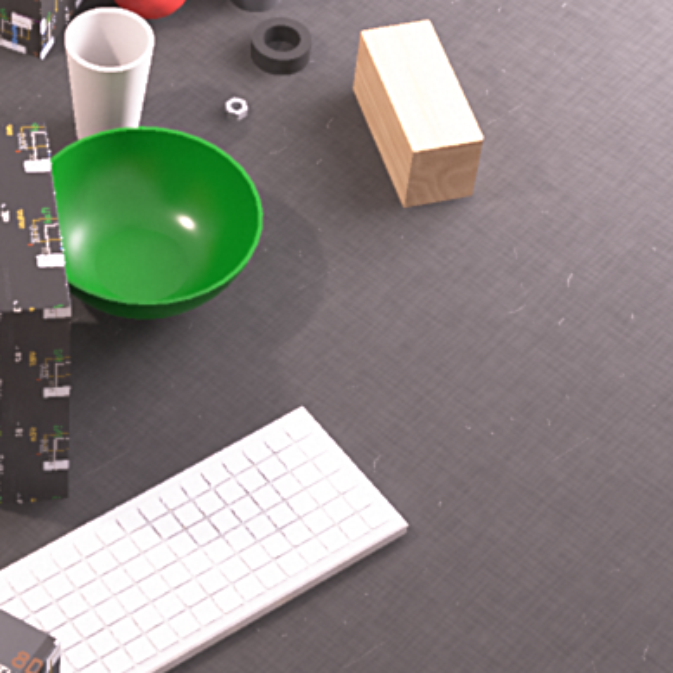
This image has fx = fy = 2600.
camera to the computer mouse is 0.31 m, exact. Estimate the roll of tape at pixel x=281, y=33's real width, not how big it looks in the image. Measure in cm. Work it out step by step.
Distance ≈ 219.8 cm
Opposite edges: (251, 46), (310, 46)
Apparent size = 310 − 251 = 59 px
True size = distance × apparent size / focal length = 219.8 × 59 / 2600 = 5.0 cm
